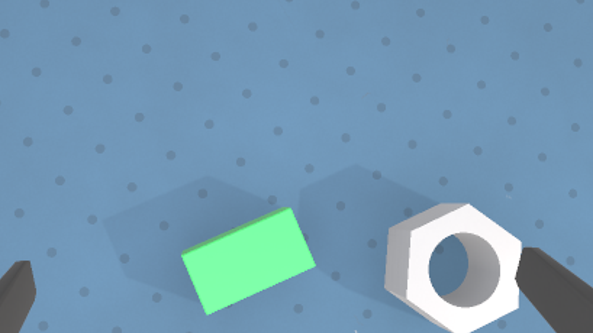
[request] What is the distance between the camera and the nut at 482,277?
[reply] Estimated at 191 millimeters.
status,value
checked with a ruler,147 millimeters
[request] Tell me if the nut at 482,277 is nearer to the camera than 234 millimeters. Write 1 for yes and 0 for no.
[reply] 1
